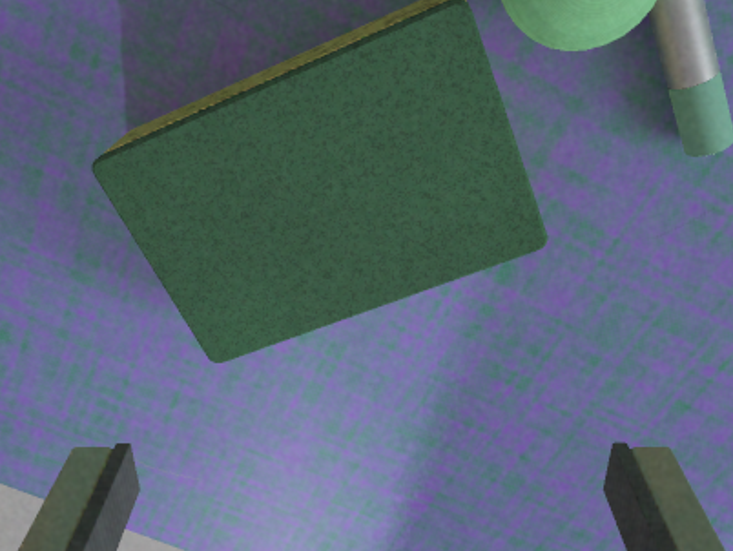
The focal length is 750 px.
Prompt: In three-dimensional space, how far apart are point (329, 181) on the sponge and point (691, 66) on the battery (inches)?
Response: 4.2

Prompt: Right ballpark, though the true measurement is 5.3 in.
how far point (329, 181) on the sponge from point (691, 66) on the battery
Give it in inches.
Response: 5.3

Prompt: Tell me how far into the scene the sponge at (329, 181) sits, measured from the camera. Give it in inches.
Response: 10.6

